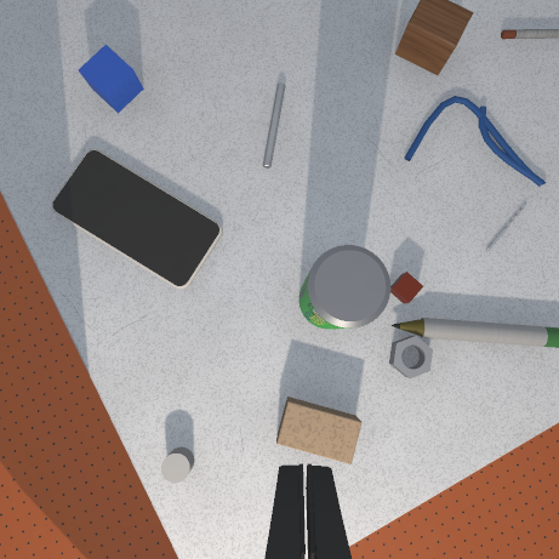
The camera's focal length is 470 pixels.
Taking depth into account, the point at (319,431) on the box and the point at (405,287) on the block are 14.1 cm apart.
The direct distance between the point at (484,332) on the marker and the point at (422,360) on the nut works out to 5.9 cm.
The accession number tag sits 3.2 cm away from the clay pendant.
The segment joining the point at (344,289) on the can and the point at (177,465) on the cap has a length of 21.4 cm.
